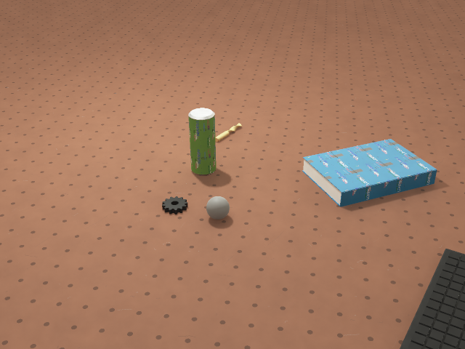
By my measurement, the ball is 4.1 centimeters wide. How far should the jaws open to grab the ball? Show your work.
Real size = 4.1 cm (from the question)
Answer: 4.1 cm
